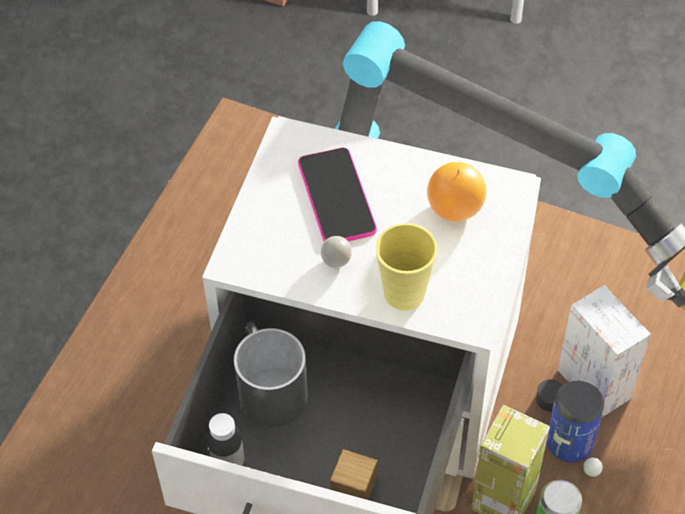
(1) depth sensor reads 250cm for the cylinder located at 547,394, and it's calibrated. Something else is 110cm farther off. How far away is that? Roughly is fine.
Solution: 360cm
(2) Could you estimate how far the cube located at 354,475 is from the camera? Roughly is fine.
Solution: 214cm
